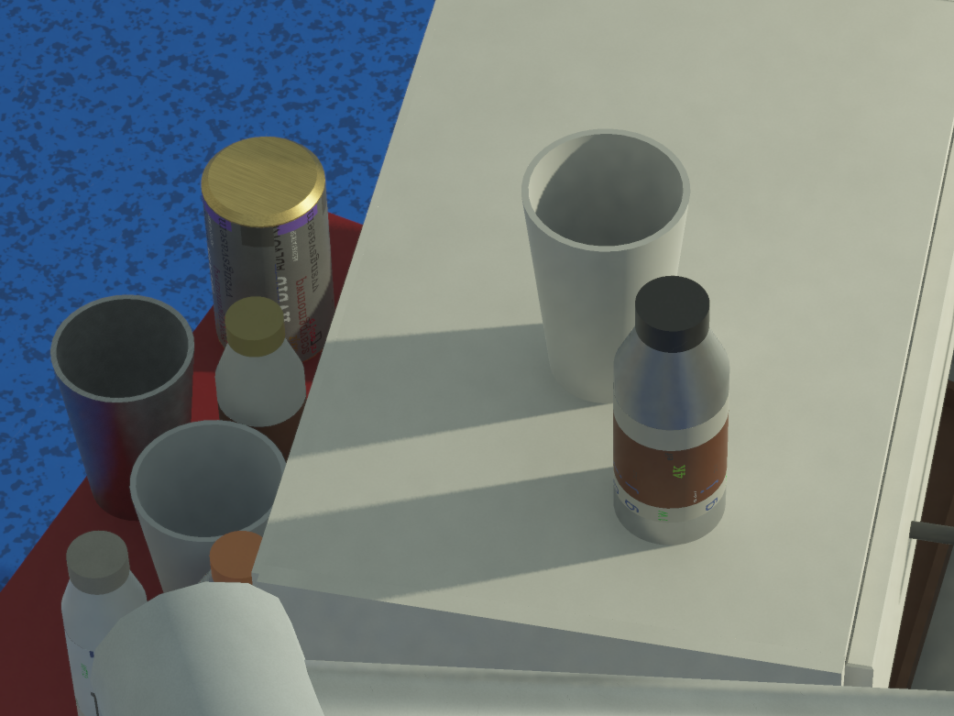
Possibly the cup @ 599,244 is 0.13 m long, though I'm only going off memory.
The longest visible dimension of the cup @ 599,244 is 0.12 m.
